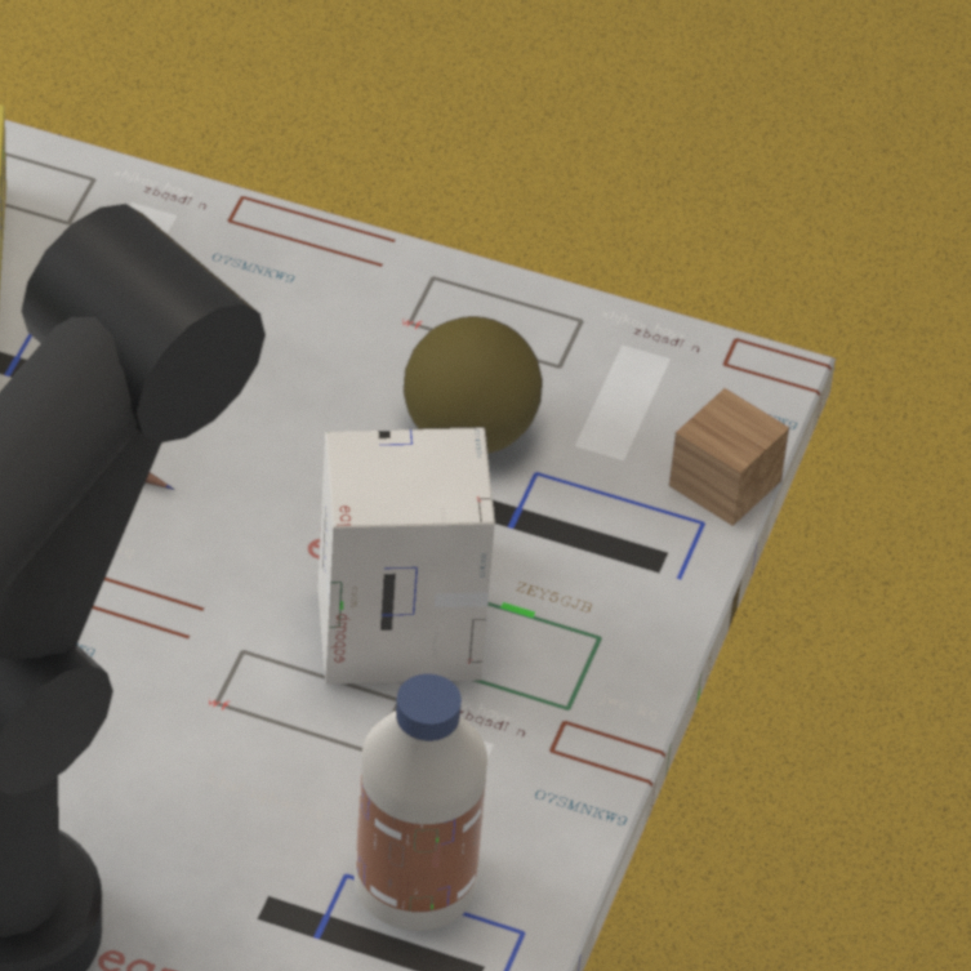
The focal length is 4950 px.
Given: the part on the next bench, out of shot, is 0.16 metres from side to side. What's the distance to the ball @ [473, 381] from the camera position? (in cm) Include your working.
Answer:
Real size ≈ 7.1 cm
Endpoints: (409, 357), (539, 403)
Size in the image = √((539 - 409)² + (403 - 357)²) = 138 px
Depth = focal length × real size / size in the image = 4950 × 7.1 / 138 = 254.7 cm
